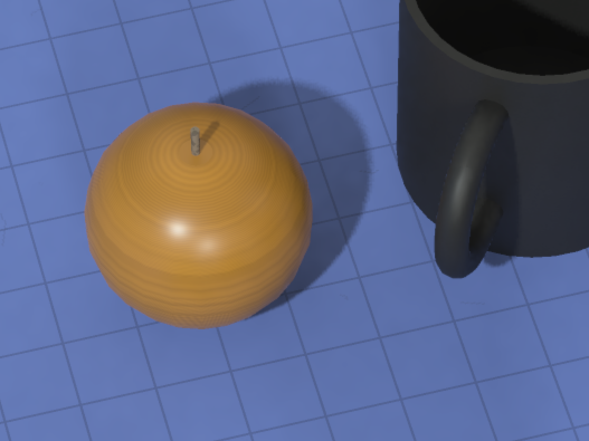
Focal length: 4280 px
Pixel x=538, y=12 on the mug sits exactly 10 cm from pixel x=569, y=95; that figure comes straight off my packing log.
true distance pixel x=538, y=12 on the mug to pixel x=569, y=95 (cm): 10
